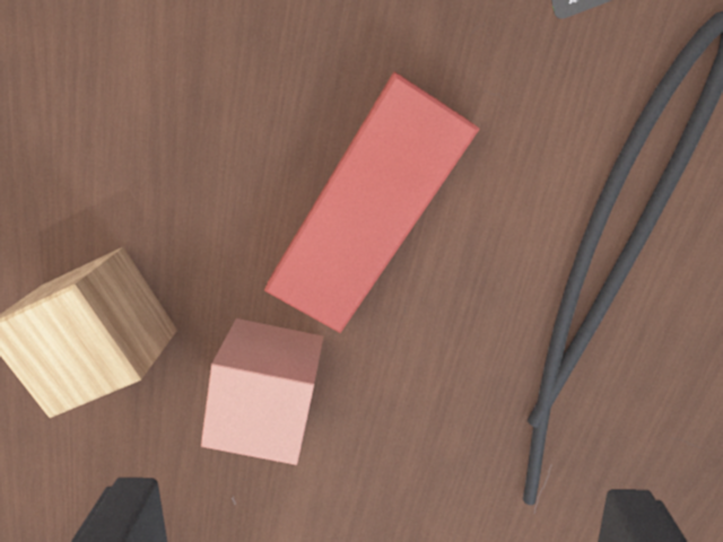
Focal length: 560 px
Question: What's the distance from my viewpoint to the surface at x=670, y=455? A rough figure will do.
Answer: 28 cm

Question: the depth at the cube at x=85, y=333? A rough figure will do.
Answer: 21 cm

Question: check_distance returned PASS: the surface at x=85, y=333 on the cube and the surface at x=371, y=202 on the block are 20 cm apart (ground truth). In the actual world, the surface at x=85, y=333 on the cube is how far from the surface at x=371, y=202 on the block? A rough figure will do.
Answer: 20 cm

